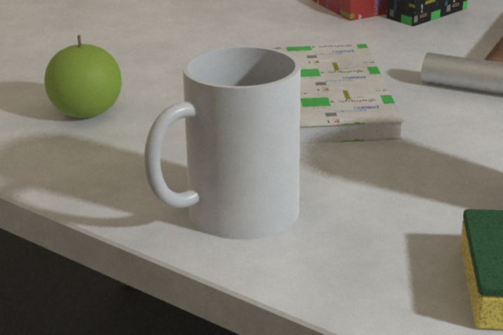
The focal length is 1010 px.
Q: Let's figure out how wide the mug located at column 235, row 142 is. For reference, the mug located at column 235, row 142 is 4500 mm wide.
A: Roughly 100 mm. The 4500 mm figure must have the wrong number or unit.
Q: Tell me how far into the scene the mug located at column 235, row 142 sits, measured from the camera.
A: About 621 mm from the camera.
